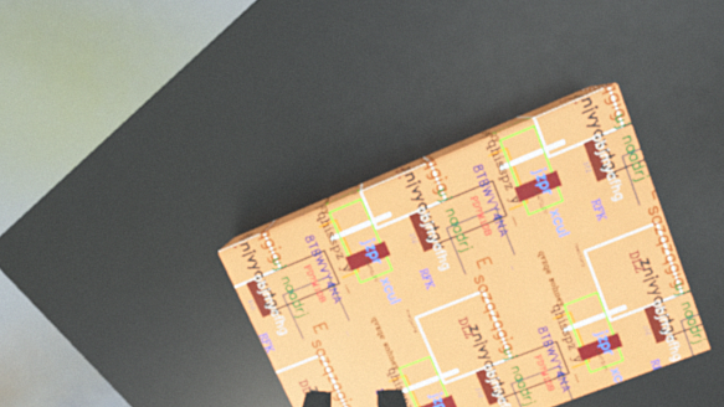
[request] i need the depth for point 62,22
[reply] 975 mm.
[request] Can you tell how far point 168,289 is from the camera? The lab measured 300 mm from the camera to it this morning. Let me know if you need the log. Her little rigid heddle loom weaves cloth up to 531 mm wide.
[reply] 300 mm.
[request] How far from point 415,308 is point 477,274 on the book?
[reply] 37 mm.
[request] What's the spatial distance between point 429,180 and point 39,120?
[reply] 1054 mm.
